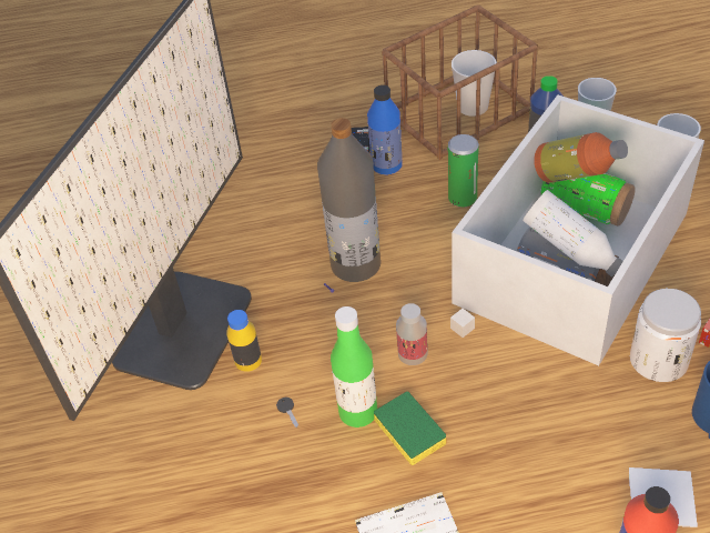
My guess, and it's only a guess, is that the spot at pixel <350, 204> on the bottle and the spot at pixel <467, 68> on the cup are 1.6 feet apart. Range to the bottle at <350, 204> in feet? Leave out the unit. 5.1
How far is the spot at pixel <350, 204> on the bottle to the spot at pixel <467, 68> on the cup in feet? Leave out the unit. 1.8
